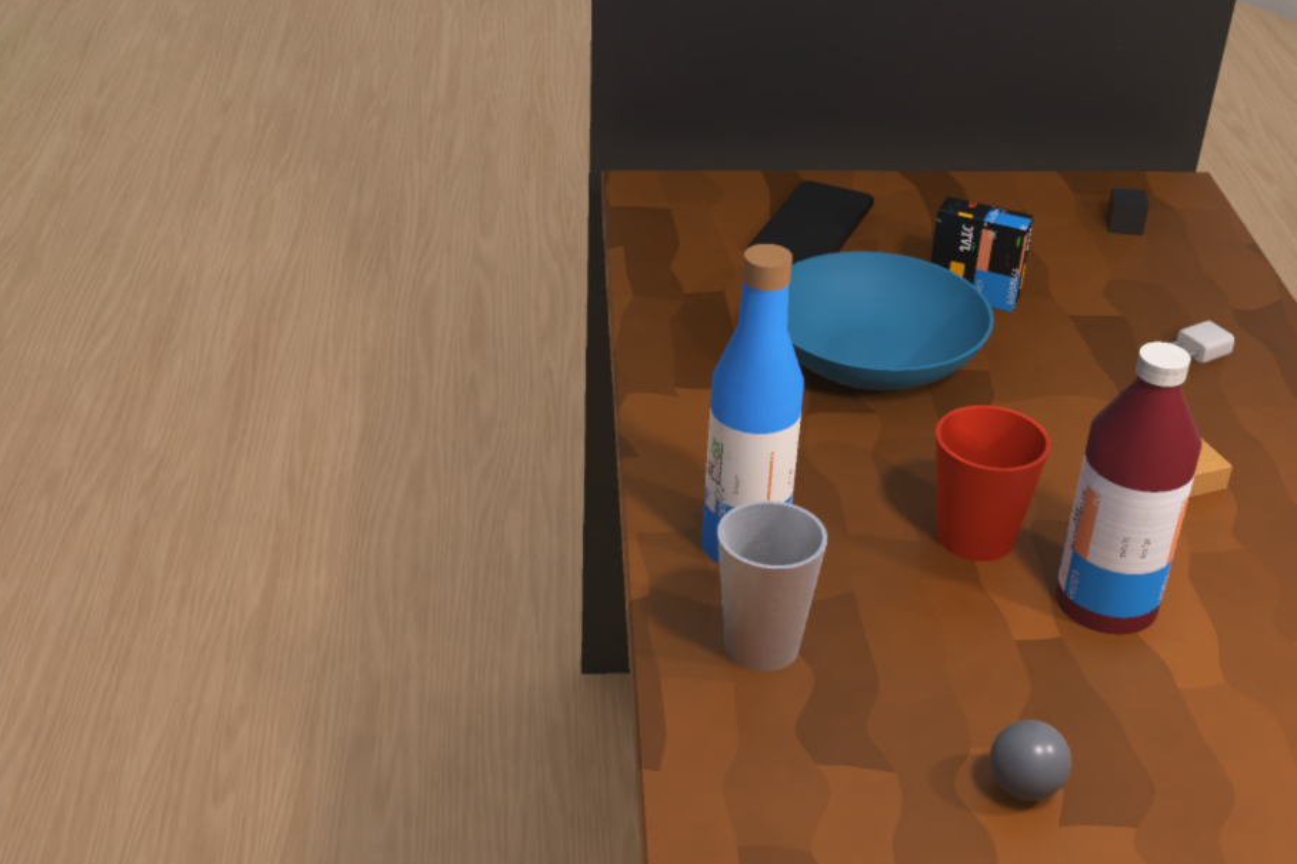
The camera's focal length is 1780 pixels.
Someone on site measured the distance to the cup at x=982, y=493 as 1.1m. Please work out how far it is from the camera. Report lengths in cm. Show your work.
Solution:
Depth = 110.0 cm, as given
There's nothing to calculate: the depth is 110.0 cm.
